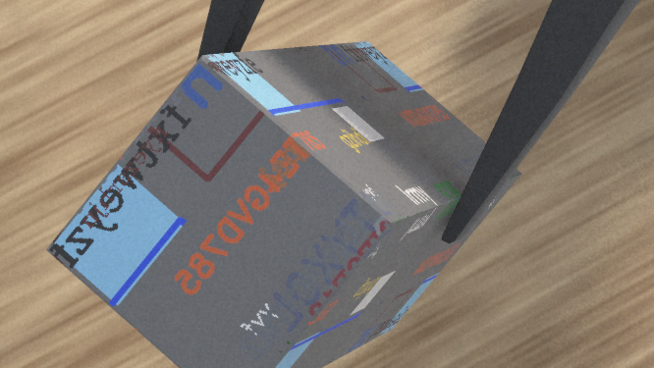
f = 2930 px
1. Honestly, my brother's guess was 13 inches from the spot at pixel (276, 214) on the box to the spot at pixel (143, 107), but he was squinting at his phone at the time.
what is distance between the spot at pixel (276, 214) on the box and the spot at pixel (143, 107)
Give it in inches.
The Euclidean distance from the spot at pixel (276, 214) on the box to the spot at pixel (143, 107) measures 14.5 inches.
